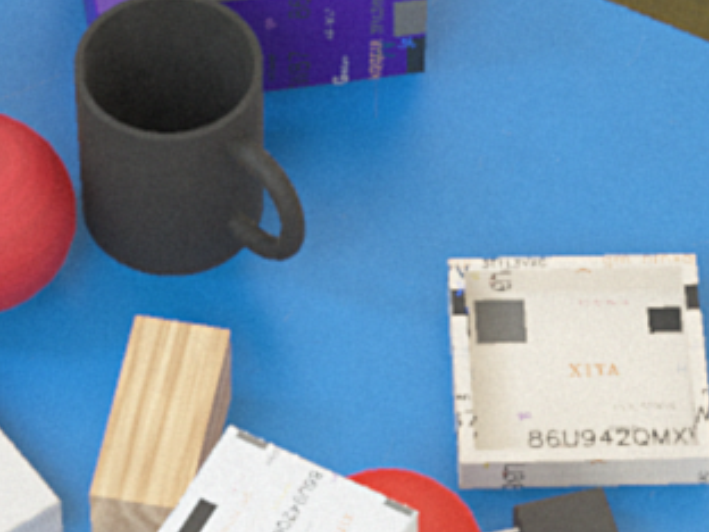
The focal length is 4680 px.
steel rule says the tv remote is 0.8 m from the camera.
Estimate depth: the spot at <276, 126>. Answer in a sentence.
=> It's roughly 1.89 m from the lens.
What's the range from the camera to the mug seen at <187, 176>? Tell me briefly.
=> Approximately 1.8 m.
